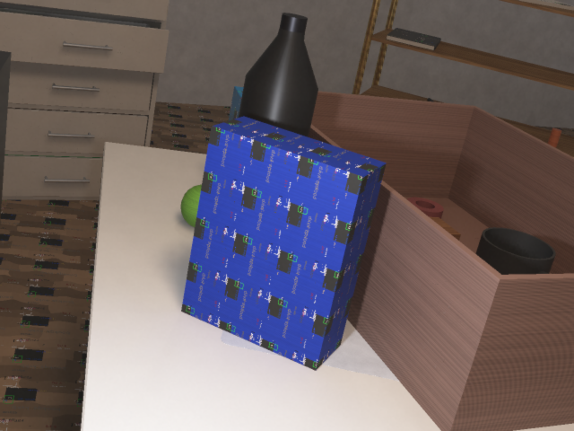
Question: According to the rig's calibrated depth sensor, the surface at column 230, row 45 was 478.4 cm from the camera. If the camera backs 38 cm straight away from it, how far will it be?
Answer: 516.4 cm

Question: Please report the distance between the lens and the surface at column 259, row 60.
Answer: 109.9 cm

